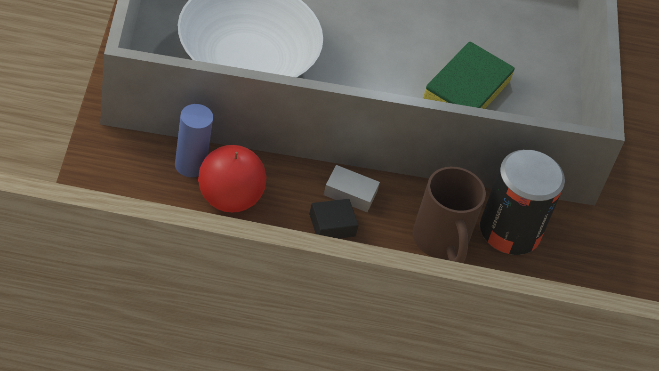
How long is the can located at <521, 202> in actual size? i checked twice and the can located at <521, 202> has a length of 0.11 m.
0.11 m

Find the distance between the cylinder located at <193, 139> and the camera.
1.5 m

